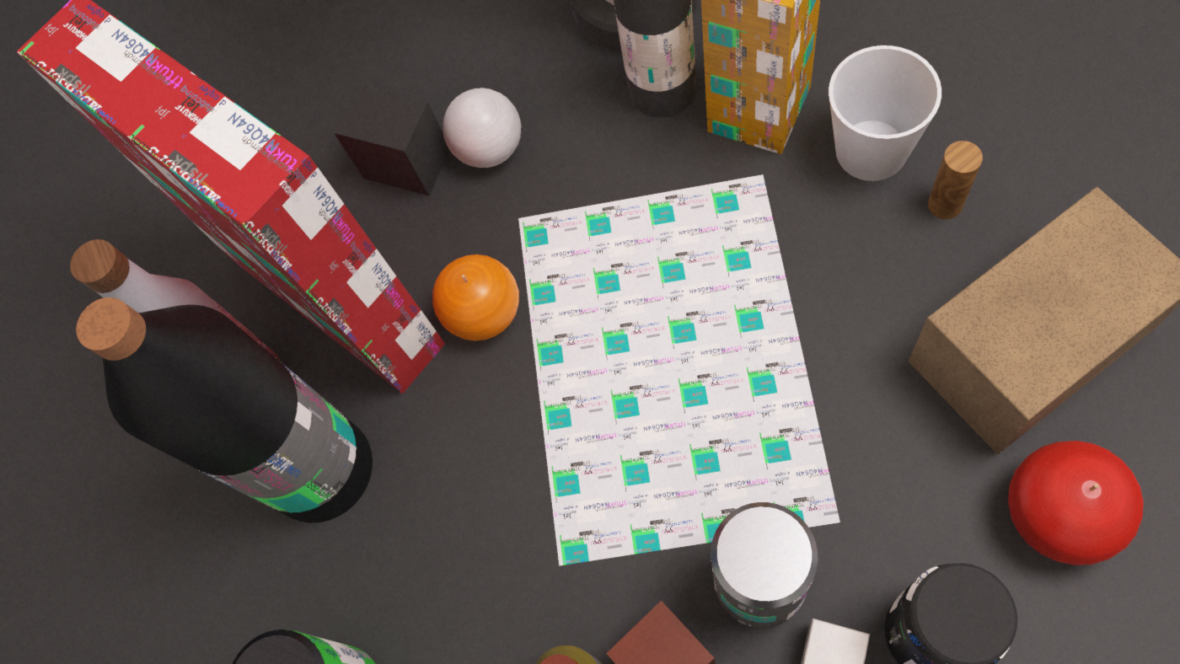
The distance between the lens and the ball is 86.8 centimetres.
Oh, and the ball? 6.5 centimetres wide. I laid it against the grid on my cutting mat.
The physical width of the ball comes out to 6.5 centimetres.
